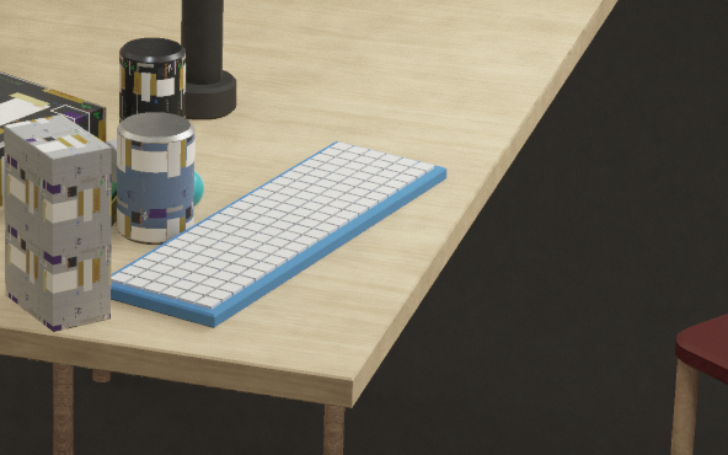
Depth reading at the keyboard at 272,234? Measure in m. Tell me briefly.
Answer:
Roughly 3.21 m from the viewpoint.
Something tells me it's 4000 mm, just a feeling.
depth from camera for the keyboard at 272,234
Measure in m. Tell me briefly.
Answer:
It's 3.21 m away.
